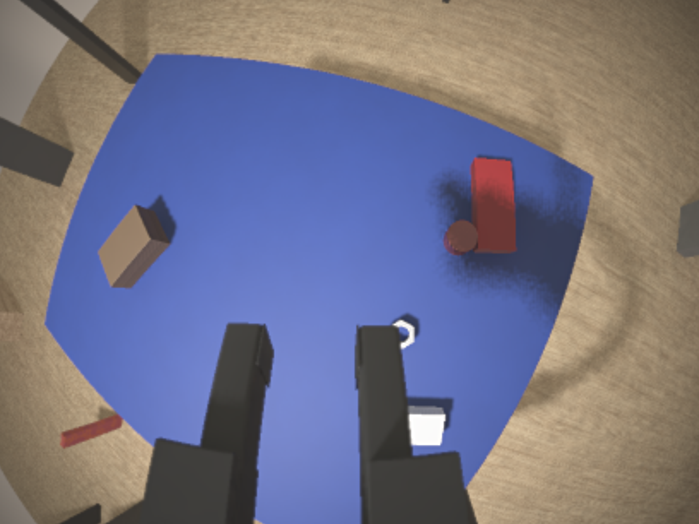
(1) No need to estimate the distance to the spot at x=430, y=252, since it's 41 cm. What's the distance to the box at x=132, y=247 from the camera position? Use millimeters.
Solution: 428
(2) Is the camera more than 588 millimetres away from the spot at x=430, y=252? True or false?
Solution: False
